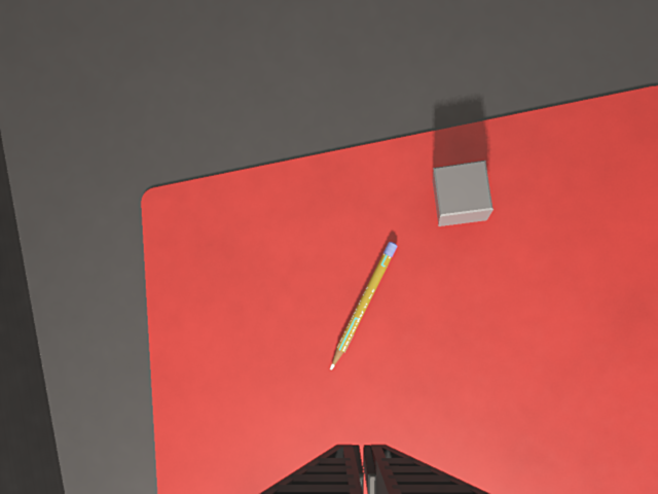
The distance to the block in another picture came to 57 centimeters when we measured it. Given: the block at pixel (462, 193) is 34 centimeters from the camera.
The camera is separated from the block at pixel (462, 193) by 34 centimeters.
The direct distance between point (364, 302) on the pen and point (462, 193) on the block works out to 11.1 centimeters.
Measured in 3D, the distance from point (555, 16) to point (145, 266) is 41.2 centimeters.
